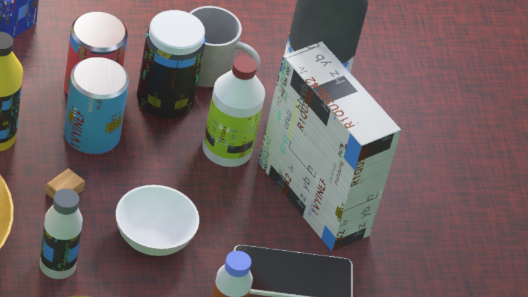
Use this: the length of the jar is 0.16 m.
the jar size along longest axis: 0.16 m.
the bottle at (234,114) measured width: 0.07 m.
